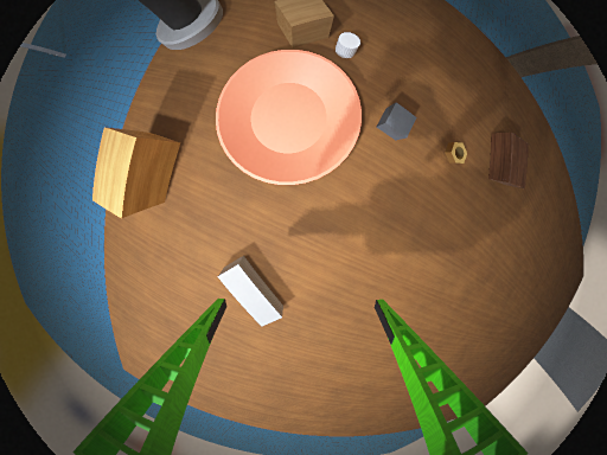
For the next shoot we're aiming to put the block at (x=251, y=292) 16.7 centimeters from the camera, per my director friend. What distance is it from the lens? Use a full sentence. The block at (x=251, y=292) is at a depth of 22.7 centimeters.
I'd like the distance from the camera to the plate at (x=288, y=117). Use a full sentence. Along the camera's viewing axis, the plate at (x=288, y=117) is 19.4 centimeters out.
